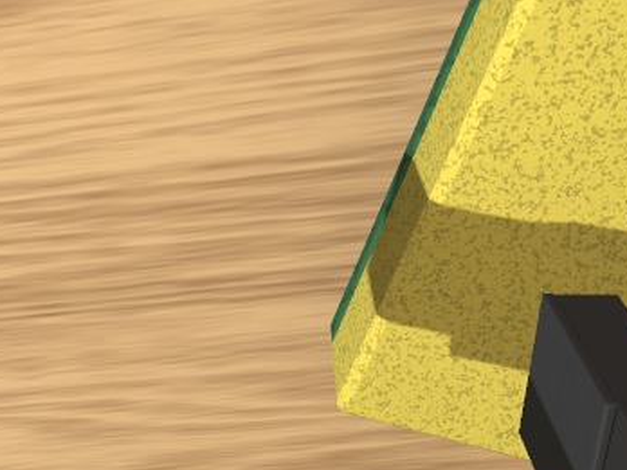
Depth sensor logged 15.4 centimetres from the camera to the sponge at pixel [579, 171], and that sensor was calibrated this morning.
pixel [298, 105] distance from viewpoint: 17.5 centimetres
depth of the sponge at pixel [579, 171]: 15.4 centimetres
